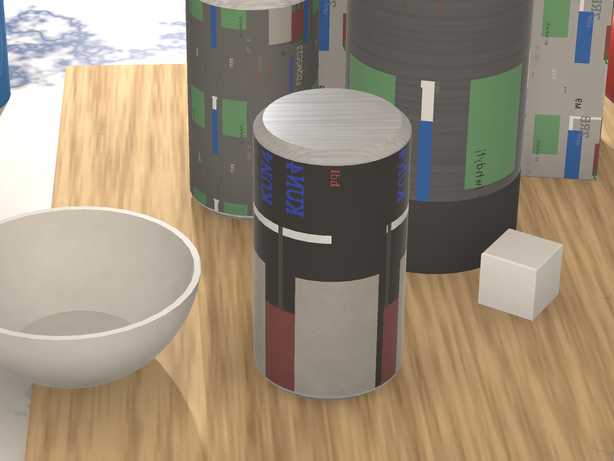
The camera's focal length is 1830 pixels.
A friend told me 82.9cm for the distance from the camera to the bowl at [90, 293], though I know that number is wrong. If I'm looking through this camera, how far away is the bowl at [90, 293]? about 84.8cm
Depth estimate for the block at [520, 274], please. about 84.2cm
